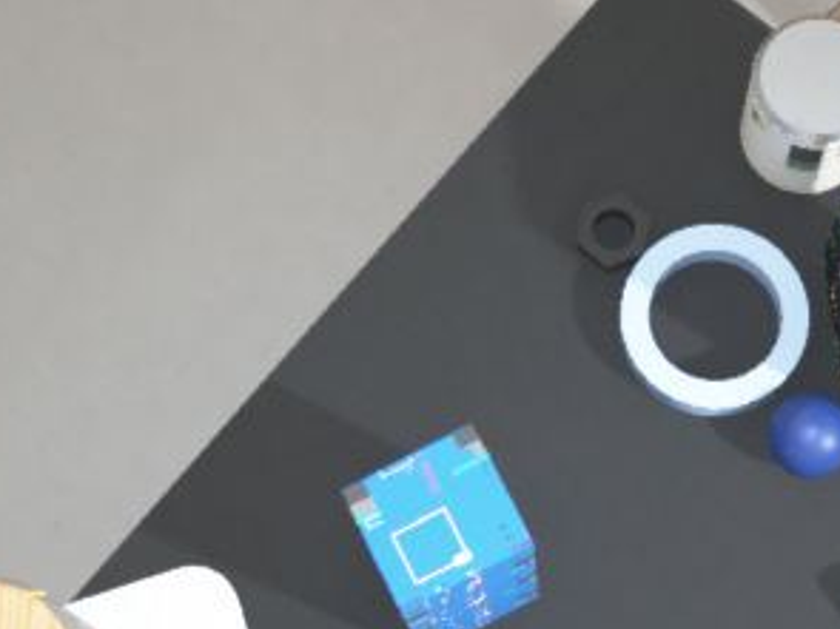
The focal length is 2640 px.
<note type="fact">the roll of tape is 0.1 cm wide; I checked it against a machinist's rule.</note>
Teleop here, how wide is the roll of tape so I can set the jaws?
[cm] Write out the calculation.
0.1 cm can't be right, so I'll go by the picture.
Depth ≈ 148.3 cm
Endpoints: (622, 320), (807, 320)
Span in pixels = 807 - 622 = 185 px
Real span = depth × span in pixels / focal length = 148.3 × 185 / 2640 = 10.4 cm
